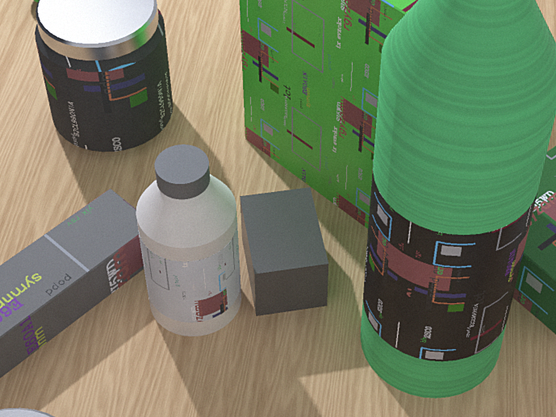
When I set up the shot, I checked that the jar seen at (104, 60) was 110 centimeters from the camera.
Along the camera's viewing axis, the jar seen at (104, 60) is 110 centimeters out.
